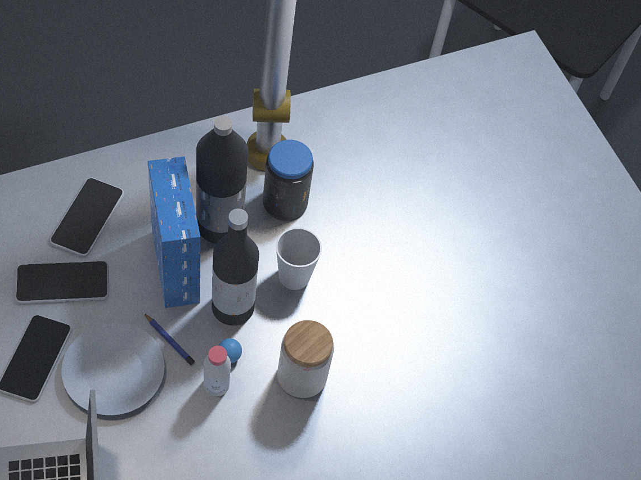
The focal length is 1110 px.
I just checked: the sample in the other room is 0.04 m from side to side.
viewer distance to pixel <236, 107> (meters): 3.06
